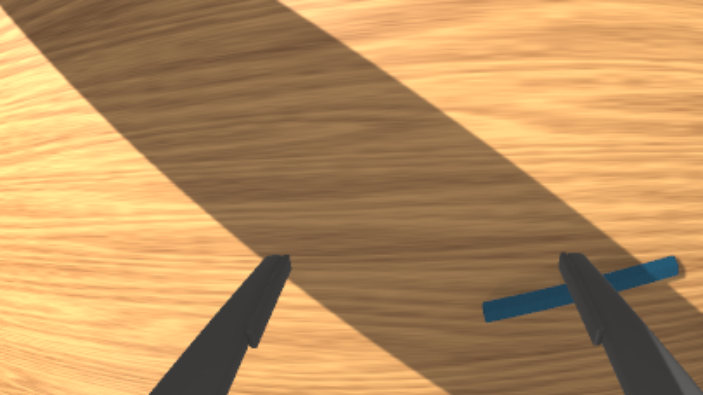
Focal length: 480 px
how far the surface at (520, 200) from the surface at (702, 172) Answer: 7.4 centimeters
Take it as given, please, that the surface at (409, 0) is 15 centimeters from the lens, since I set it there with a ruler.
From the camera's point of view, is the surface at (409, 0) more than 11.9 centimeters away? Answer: yep
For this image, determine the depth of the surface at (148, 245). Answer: 20.4 centimeters
